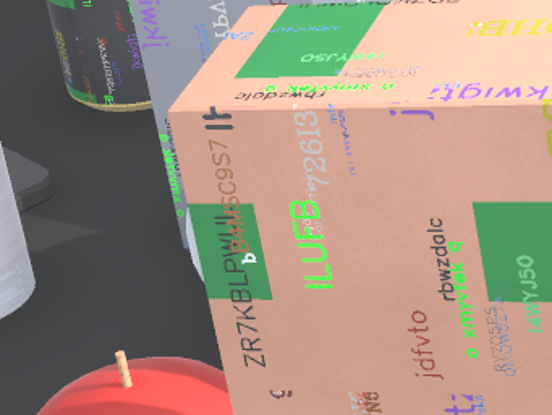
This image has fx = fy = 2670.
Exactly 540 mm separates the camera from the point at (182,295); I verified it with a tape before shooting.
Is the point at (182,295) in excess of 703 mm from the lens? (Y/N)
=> N
